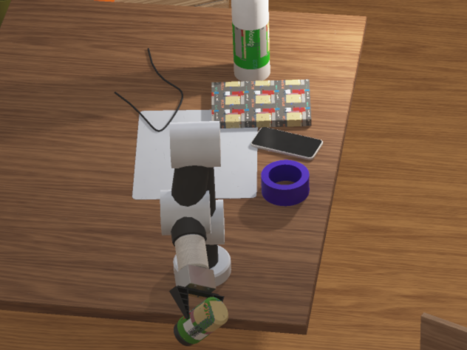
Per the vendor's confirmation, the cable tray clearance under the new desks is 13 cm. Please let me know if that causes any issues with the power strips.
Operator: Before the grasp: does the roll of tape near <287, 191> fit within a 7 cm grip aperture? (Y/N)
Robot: N
